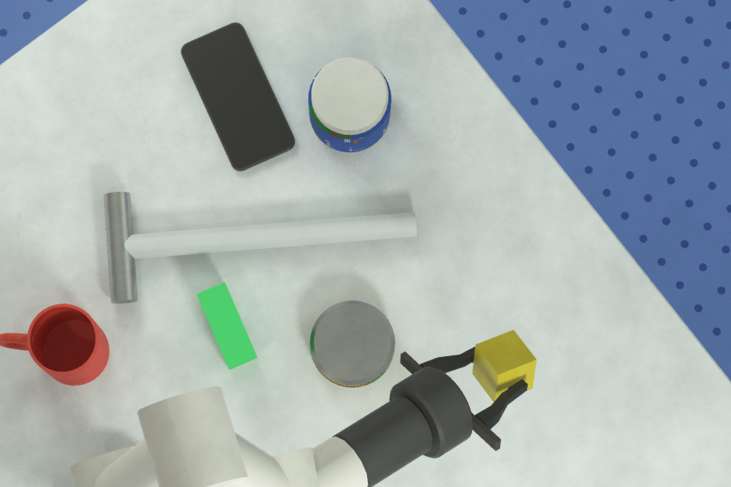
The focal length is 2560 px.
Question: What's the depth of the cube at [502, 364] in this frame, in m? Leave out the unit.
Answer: 2.31

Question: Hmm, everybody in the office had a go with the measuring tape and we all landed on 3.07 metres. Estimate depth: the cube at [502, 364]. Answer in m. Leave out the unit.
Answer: 3.07

